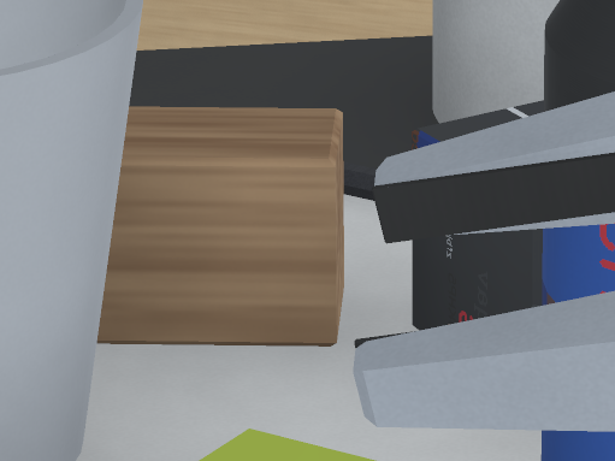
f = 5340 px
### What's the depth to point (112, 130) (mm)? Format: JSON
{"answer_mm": 950}

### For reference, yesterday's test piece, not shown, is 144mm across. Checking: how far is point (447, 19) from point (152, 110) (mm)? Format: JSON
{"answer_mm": 107}

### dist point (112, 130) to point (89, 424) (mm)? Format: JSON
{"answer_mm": 71}

